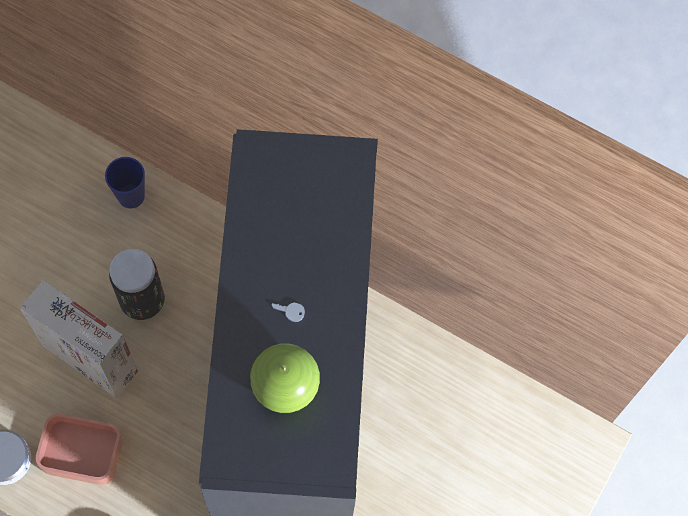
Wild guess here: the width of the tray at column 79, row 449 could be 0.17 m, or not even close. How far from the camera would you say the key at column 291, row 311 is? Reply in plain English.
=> The z-distance from the camera to the key at column 291, row 311 is 1.74 m.
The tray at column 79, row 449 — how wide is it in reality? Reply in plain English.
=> Measured across, the tray at column 79, row 449 comes to 0.13 m.
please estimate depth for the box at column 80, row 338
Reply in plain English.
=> The distance from the camera to the box at column 80, row 338 is 2.17 m.
